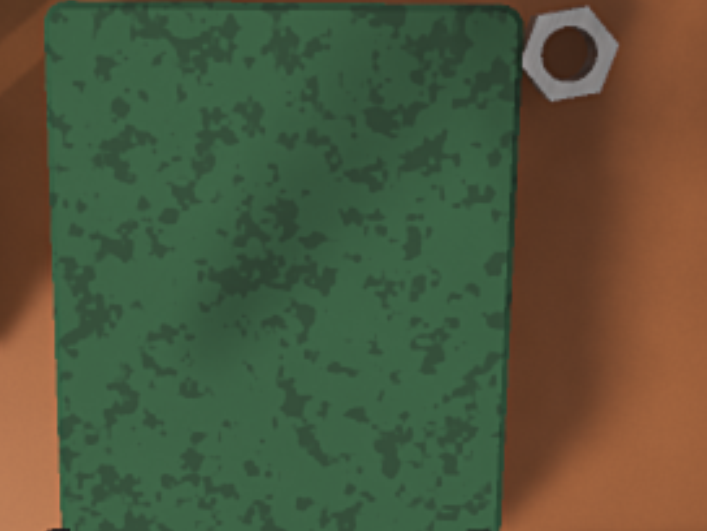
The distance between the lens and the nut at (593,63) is 168 mm.
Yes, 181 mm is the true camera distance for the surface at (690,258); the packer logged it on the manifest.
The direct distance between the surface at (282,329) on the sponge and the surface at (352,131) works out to 28 mm.
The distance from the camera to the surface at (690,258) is 181 mm.
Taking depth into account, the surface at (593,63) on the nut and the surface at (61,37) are 79 mm apart.
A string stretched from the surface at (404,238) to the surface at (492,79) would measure 24 mm.
